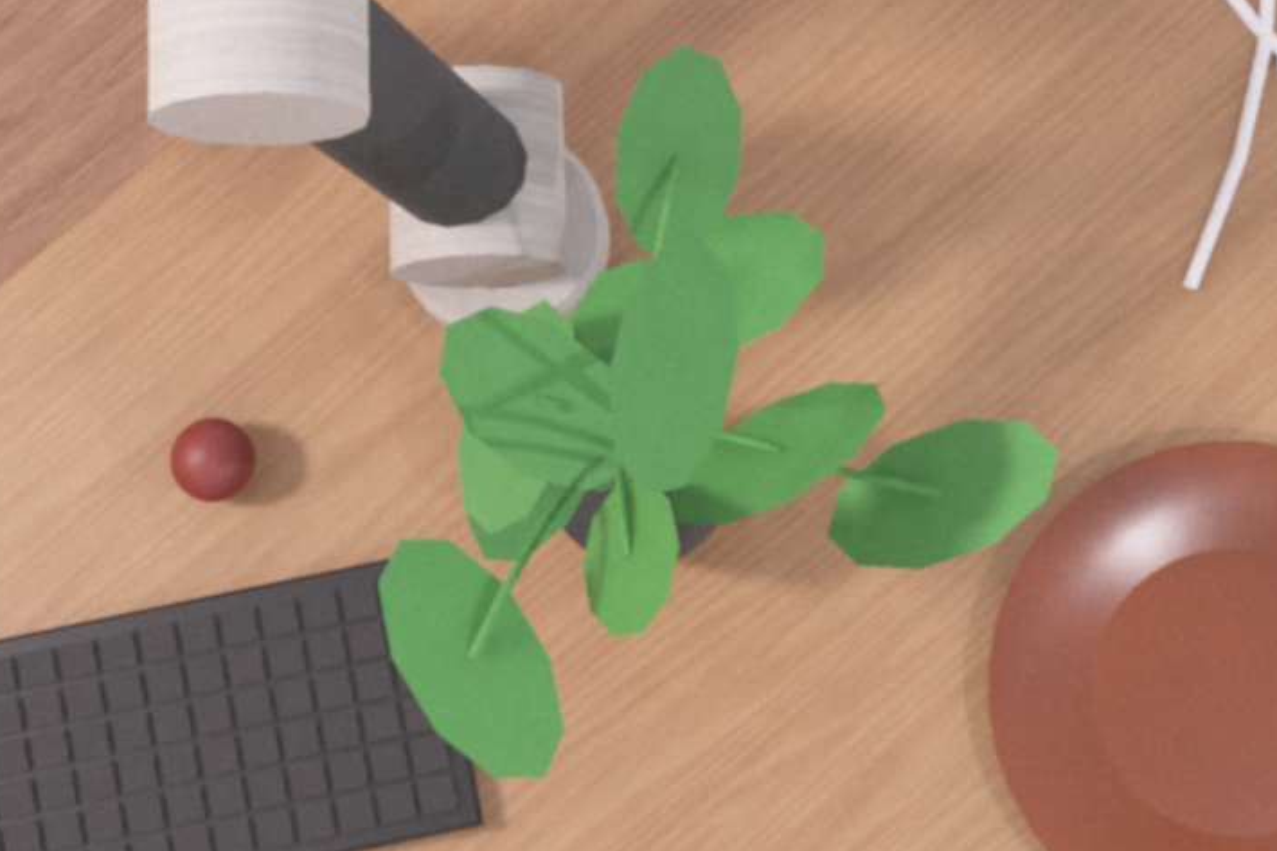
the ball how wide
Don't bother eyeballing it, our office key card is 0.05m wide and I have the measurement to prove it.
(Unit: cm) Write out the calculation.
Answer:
Depth ≈ 149.0 cm
Edge pixels: (169, 459), (254, 459)
Apparent size = 254 - 169 = 85 px
Focal length ≈ 3200 px
Actual size = depth · apparent size / focal length = 149.0 · 85 / 3200 = 4.0 cm
